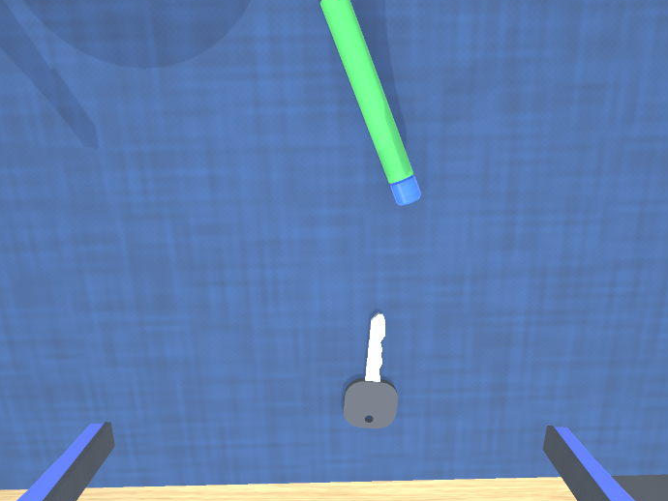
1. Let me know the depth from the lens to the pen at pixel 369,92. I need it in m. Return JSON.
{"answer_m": 0.145}
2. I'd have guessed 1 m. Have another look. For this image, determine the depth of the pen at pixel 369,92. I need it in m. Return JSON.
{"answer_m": 0.145}
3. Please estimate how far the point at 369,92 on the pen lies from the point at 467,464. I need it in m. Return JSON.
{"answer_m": 0.182}
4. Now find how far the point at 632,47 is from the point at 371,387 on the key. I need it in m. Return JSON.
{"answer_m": 0.175}
